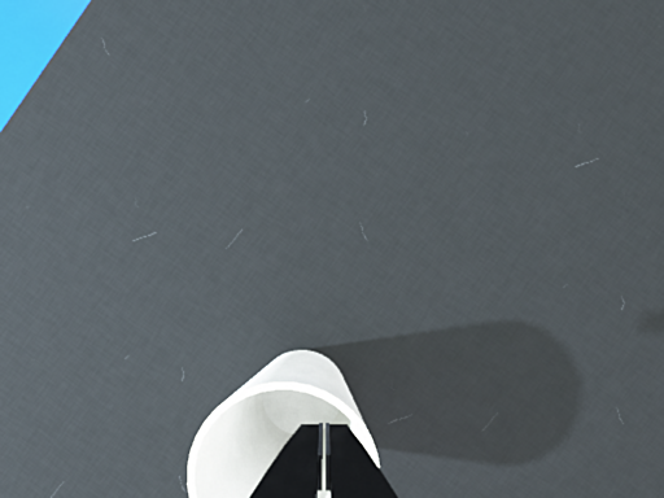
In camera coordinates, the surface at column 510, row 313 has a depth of 30.2 centimeters.
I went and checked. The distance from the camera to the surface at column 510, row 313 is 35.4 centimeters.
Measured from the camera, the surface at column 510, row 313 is 35.4 centimeters away.
